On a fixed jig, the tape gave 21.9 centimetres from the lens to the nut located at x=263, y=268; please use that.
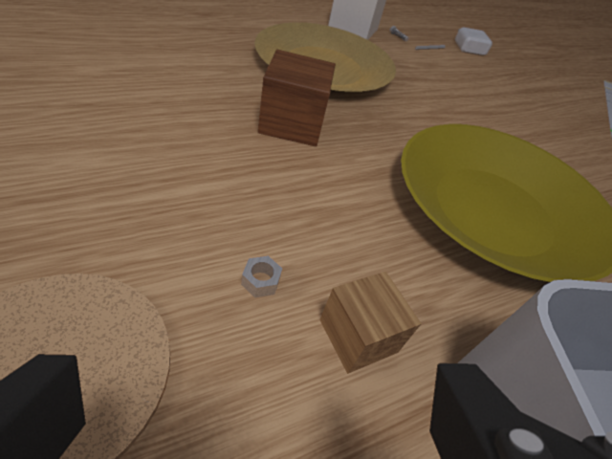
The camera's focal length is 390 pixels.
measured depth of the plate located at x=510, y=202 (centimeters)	30.2
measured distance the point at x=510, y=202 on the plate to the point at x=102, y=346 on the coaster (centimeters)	28.8
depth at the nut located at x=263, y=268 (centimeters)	21.9
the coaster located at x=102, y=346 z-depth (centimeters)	17.6
